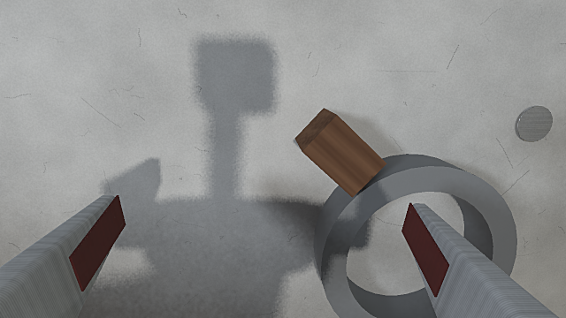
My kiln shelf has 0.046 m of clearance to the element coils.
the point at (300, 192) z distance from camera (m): 0.17
